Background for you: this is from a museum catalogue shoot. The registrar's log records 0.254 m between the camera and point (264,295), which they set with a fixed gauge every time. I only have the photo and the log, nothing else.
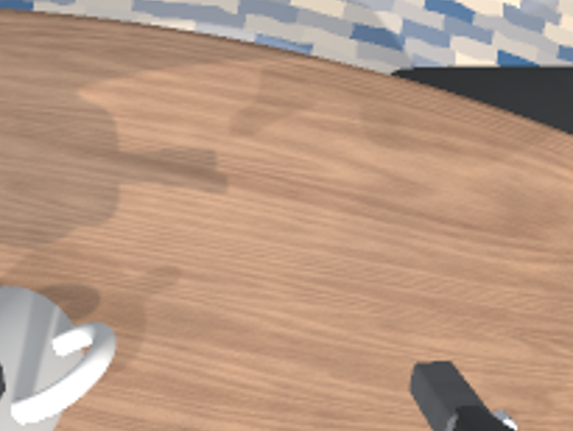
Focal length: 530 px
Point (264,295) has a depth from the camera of 0.254 m.
